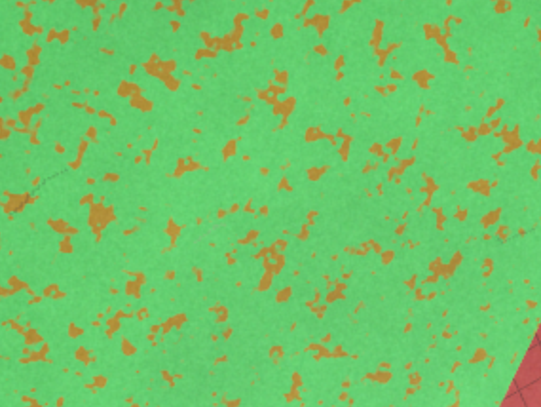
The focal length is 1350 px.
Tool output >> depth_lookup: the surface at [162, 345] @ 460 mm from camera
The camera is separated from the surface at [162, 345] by 460 mm.
